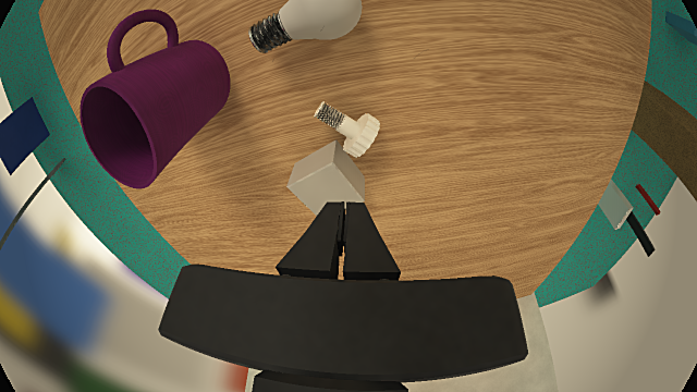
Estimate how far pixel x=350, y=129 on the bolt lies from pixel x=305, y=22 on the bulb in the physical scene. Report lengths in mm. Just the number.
93

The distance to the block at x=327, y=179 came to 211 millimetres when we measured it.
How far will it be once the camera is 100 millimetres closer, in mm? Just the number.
111

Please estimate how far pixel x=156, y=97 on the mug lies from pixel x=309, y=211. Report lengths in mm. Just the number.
223

